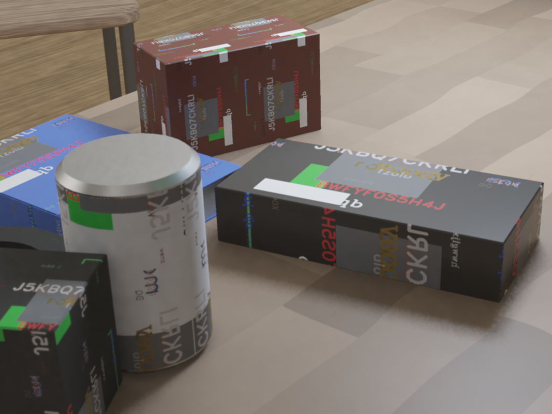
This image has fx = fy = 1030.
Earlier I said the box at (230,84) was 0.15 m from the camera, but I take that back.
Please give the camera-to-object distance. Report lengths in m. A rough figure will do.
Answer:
0.78
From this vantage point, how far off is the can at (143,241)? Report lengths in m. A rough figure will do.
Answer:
0.5
